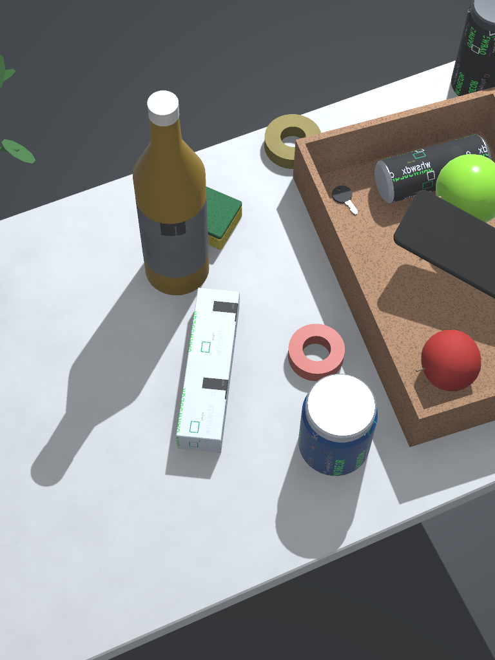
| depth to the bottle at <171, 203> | 1187 millimetres |
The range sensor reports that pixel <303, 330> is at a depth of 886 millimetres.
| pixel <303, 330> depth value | 886 millimetres |
